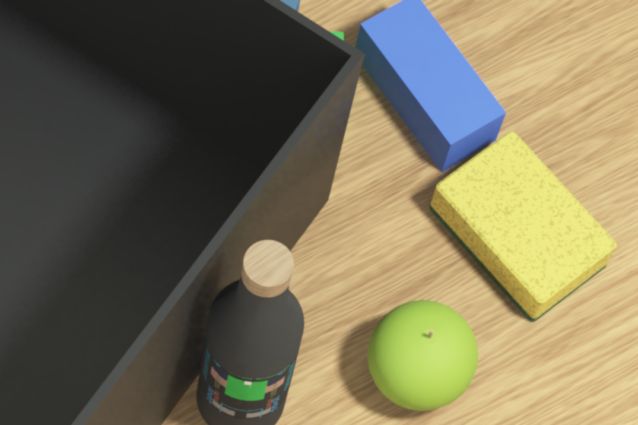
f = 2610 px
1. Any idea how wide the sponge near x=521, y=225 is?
~8 centimeters.
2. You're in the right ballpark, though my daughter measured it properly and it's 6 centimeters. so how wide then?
6 centimeters.
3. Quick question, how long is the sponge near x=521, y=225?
~9 centimeters.
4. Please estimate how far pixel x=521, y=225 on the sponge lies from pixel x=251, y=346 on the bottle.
~20 centimeters.
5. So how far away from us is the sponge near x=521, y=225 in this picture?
~135 centimeters.
